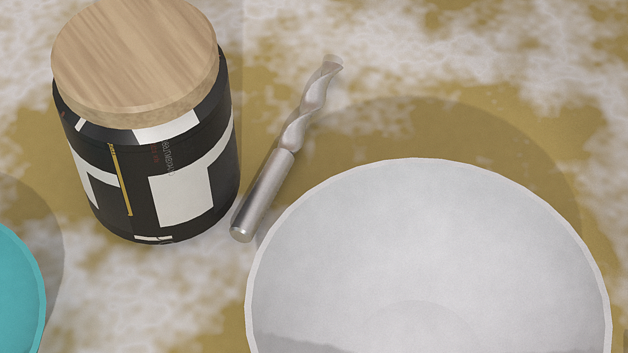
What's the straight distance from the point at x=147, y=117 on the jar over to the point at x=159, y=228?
3.2 inches

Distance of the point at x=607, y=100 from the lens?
22.2 inches

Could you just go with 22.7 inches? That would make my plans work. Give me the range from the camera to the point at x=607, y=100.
22.2 inches

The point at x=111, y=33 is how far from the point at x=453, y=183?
6.9 inches

